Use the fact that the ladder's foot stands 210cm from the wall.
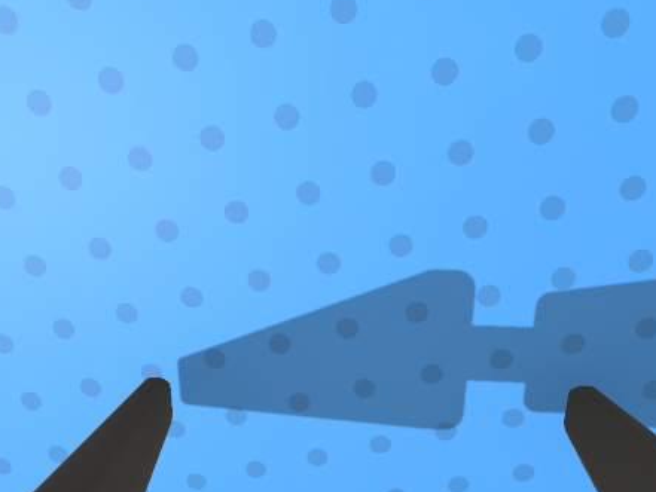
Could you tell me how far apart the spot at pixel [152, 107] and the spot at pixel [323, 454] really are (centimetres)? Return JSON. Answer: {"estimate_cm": 9.3}
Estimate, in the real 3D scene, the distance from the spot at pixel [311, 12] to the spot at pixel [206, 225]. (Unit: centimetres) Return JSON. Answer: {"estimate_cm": 5}
